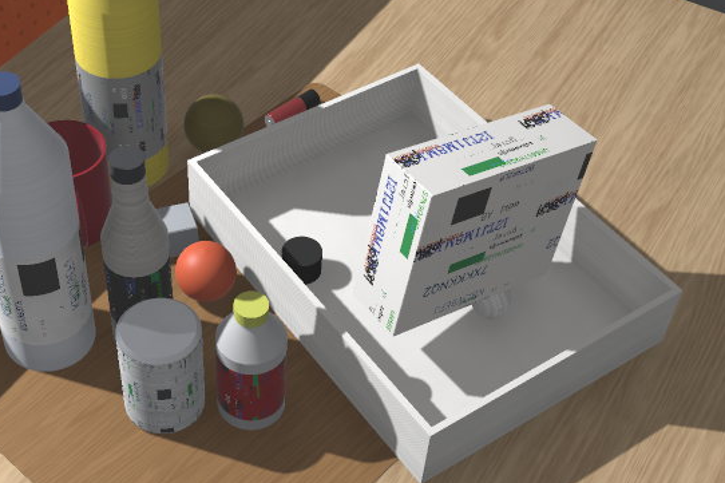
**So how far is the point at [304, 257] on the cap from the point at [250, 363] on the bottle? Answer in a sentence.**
The direct distance between the point at [304, 257] on the cap and the point at [250, 363] on the bottle works out to 20.3 cm.

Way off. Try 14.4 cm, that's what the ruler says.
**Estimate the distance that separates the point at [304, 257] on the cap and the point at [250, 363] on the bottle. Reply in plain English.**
Straight-line distance, the point at [304, 257] on the cap to the point at [250, 363] on the bottle: 14.4 cm.

